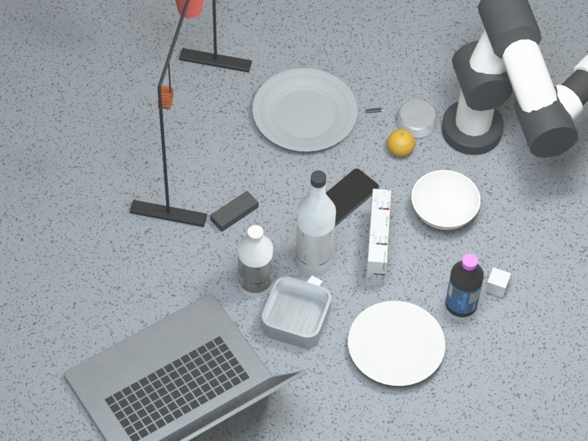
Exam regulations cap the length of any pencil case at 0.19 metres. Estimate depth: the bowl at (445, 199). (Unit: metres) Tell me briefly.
Roughly 3.48 metres.
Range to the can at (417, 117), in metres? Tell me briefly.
Close to 3.56 metres.
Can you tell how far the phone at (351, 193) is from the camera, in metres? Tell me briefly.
Looks like 3.48 metres.
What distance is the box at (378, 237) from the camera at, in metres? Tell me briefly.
It's about 3.32 metres away.
